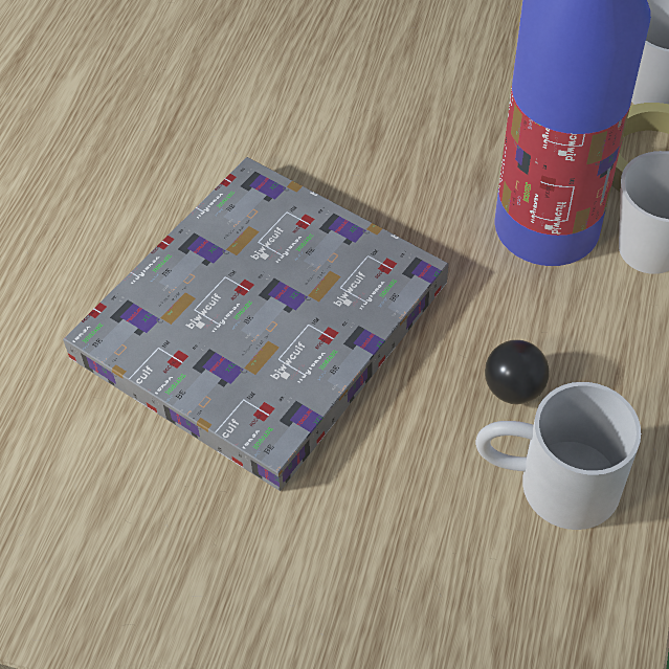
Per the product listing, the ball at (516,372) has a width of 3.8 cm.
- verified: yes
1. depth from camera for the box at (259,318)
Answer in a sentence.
The box at (259,318) is at a depth of 77.3 cm.
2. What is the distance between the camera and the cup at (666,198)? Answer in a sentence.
The cup at (666,198) has a depth from the camera of 83.4 cm.
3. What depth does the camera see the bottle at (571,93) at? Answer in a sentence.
The depth of the bottle at (571,93) is 70.8 cm.
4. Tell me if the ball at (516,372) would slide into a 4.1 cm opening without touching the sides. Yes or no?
yes
